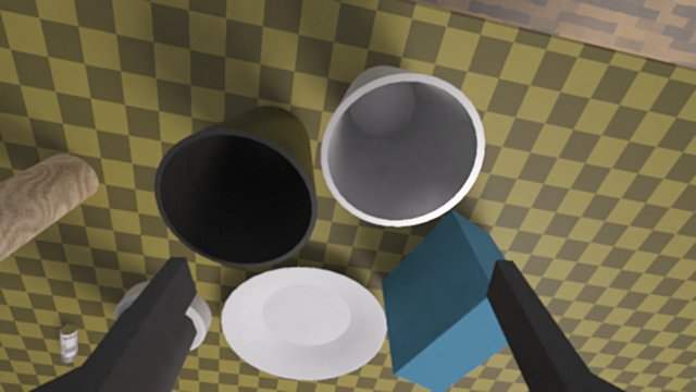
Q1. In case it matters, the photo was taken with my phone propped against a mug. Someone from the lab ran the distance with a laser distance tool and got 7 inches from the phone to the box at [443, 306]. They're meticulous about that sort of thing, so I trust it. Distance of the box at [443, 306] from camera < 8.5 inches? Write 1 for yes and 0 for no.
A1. 1

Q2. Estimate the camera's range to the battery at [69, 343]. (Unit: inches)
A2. 10.4 inches

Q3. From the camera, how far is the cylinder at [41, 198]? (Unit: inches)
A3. 6.6 inches

